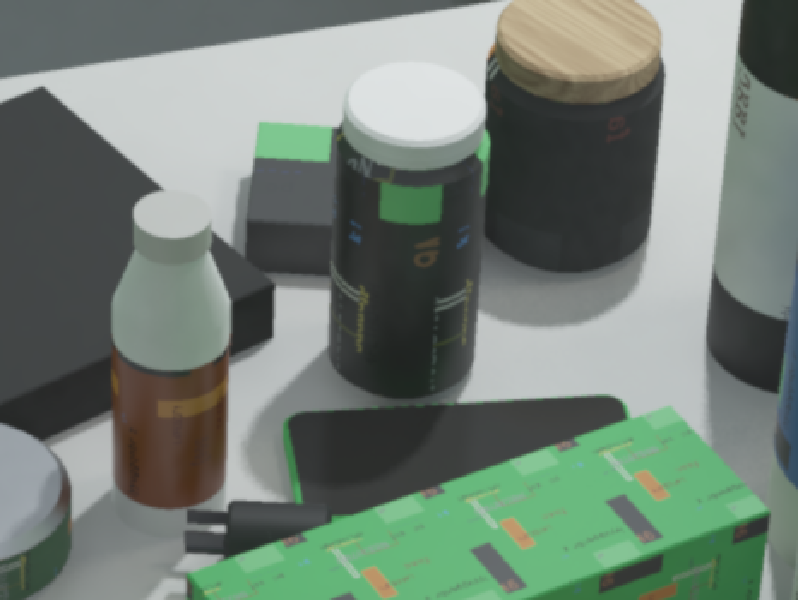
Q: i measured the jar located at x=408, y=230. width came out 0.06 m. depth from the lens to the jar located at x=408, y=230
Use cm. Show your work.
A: Physical size = 6.0 cm (from the question)
Edges: (333, 226), (482, 234)
Size in pixels = √((482 - 333)² + (234 - 226)²) = 149 px
Focal length ≈ 4480 px
Depth = focal length × physical size / size in pixels = 4480 × 6.0 / 149 = 180.4 cm
